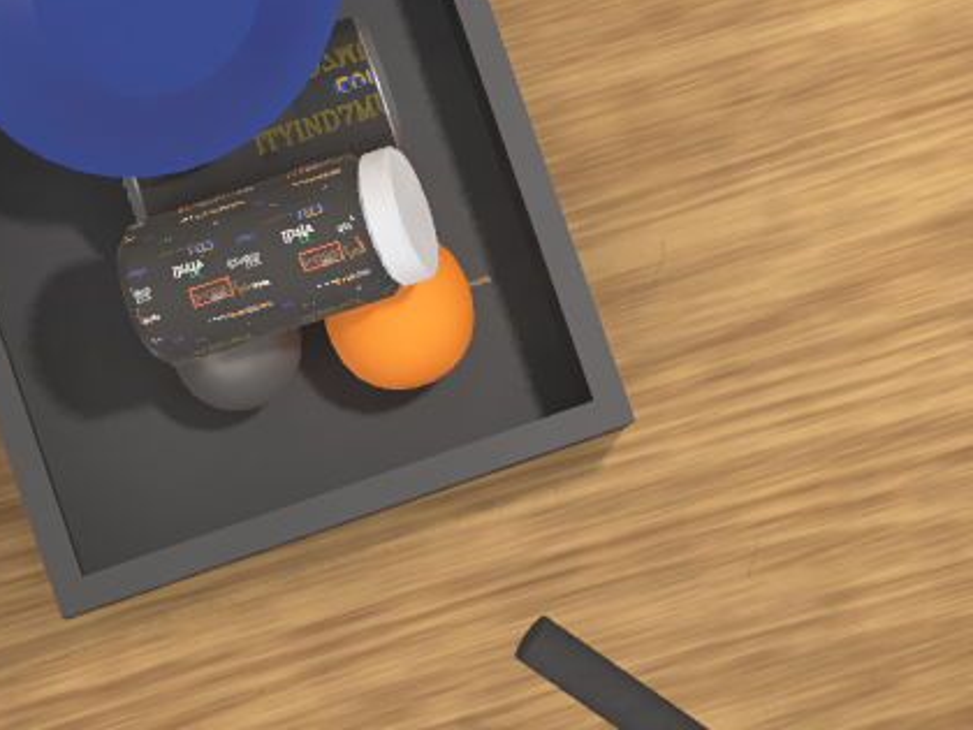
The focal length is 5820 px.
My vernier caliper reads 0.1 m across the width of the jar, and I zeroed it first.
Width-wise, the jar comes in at 0.1 m.
